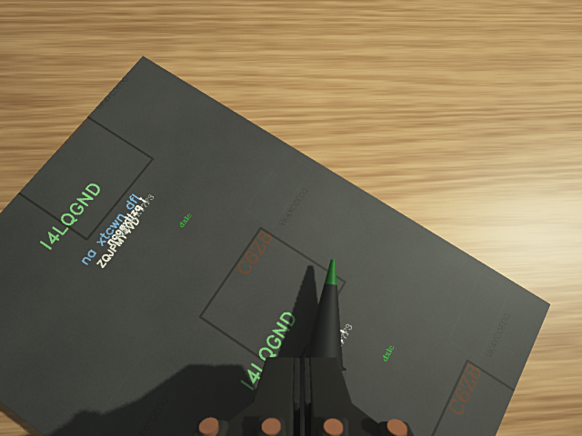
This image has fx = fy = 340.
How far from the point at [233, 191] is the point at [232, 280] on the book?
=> roughly 0.041 meters
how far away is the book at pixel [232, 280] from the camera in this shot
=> roughly 0.149 meters
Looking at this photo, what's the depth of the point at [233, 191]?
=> roughly 0.158 meters
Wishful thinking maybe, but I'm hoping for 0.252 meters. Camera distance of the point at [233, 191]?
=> roughly 0.158 meters
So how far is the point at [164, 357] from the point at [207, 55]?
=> roughly 0.161 meters
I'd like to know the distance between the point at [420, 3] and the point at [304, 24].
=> roughly 0.076 meters
